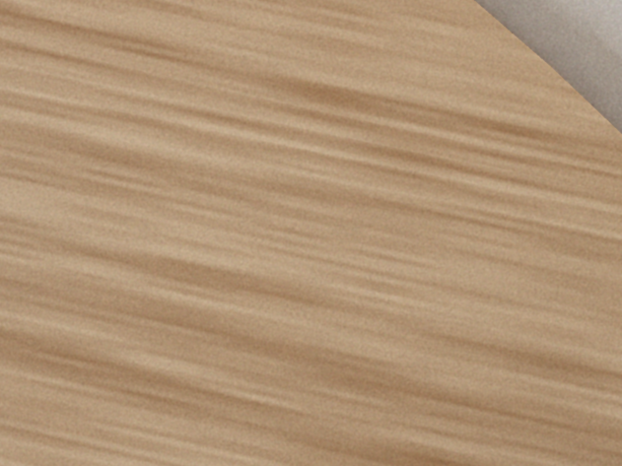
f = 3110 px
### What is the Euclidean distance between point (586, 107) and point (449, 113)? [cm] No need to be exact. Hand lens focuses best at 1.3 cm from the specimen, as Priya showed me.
3

